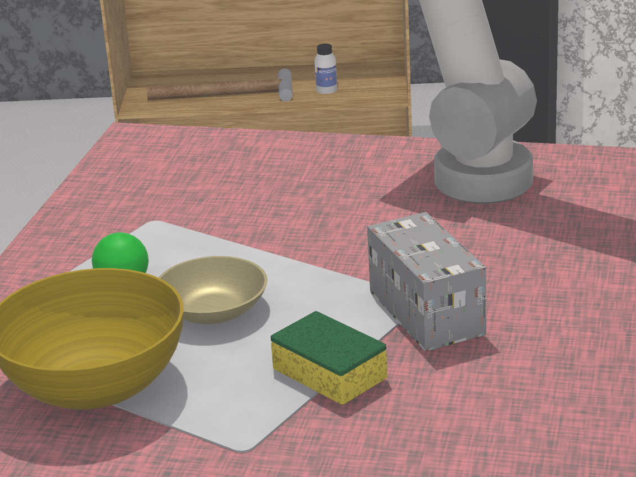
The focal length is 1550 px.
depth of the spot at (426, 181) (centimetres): 175
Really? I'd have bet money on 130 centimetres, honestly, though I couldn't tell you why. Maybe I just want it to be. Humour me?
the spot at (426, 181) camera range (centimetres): 175
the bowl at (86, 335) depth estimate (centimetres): 145
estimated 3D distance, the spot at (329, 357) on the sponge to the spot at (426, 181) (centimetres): 44
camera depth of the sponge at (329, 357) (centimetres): 136
